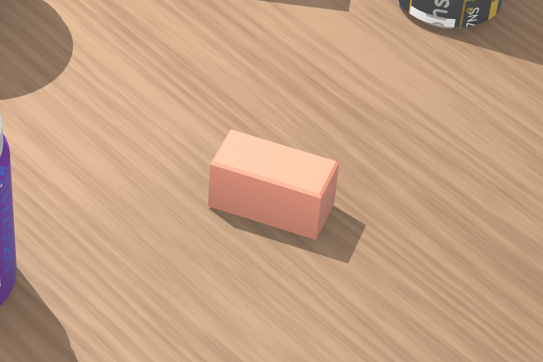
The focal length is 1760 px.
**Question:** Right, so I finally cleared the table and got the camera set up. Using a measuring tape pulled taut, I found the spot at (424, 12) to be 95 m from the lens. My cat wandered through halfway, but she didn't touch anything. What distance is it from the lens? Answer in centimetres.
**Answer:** It looks closer to 95 cm, so I'd double-check that 95 m.

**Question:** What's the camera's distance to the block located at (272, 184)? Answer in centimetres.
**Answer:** 83 cm

